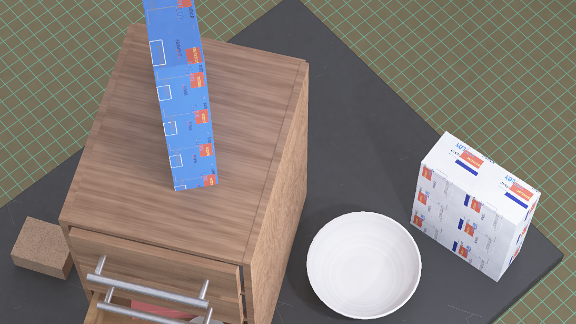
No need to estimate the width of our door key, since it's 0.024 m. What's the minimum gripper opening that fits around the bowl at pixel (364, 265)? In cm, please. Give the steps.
Depth ≈ 203.7 cm
Edges: (324, 225), (403, 304)
Size in the image = √((403 − 324)² + (304 − 225)²) = 112 px
Focal length ≈ 1400 px
Physical size = depth × size in the image ÷ focal length = 203.7 × 112 ÷ 1400 = 16.3 cm
